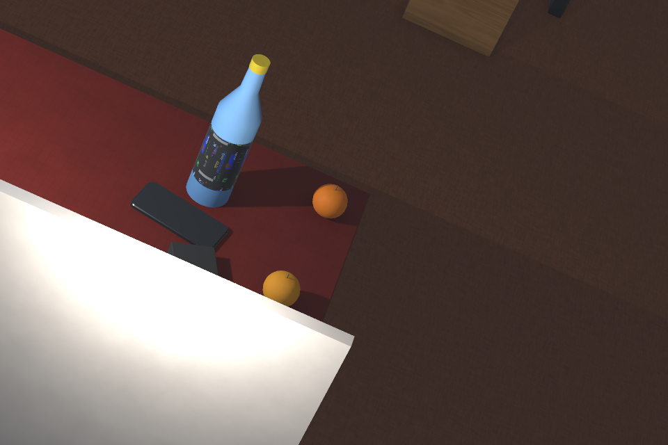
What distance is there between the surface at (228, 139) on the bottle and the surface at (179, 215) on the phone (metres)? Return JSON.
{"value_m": 0.16}
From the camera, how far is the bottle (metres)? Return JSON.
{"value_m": 2.77}
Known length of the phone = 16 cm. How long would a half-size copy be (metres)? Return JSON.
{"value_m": 0.08}
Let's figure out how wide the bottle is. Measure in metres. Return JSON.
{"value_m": 0.07}
